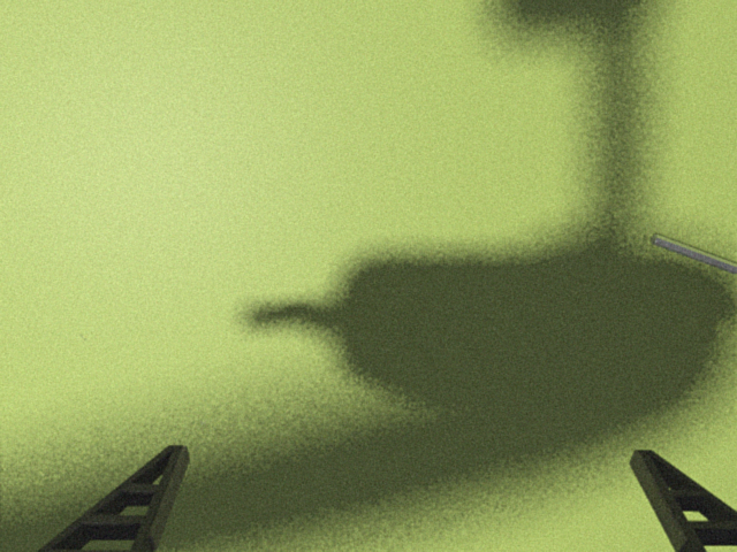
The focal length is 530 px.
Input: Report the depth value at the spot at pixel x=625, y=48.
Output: Approximately 156 millimetres.
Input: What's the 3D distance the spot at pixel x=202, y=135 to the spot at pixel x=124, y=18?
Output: Approximately 35 millimetres.
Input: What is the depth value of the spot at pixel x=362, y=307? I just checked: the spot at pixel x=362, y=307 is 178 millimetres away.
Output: 178 millimetres.
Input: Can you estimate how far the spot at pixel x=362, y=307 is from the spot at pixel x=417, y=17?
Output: Approximately 90 millimetres.
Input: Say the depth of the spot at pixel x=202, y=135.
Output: Approximately 155 millimetres.
